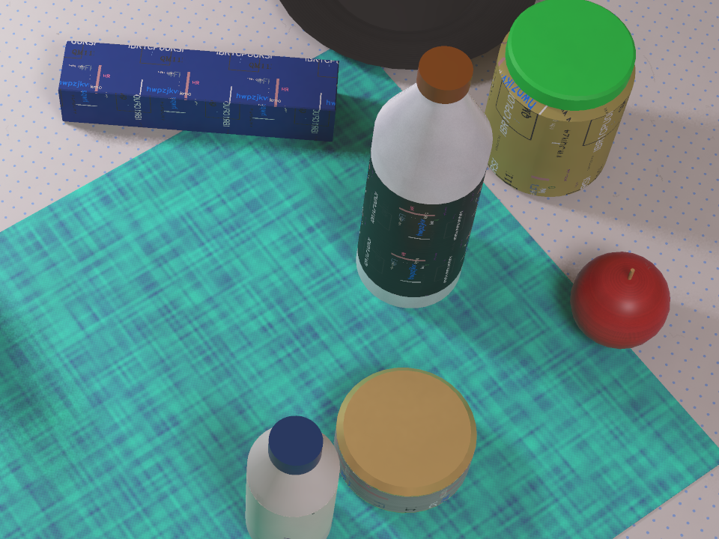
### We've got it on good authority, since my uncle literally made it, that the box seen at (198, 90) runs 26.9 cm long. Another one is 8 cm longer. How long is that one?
34.9 cm

